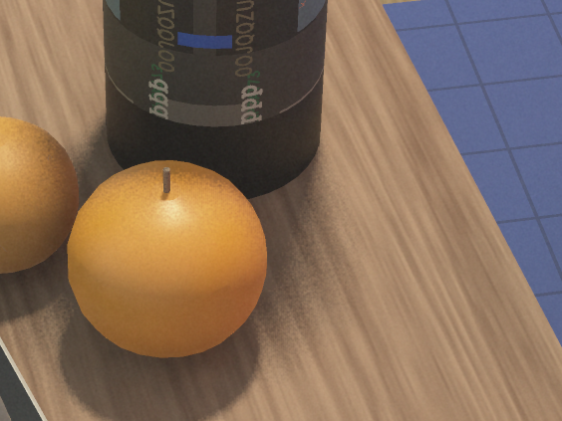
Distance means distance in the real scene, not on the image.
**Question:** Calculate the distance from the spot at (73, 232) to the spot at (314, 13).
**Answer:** Around 0.129 m

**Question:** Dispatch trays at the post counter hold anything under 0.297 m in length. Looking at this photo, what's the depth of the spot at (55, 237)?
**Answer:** Around 0.871 m

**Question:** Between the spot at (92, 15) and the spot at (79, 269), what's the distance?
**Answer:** Around 0.207 m

